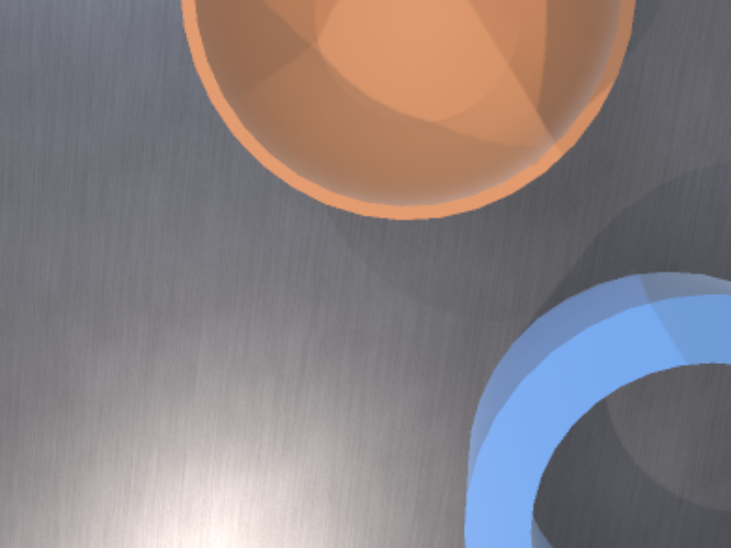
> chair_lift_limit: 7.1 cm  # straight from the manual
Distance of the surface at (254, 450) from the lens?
~24.4 cm
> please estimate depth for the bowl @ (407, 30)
~22.3 cm
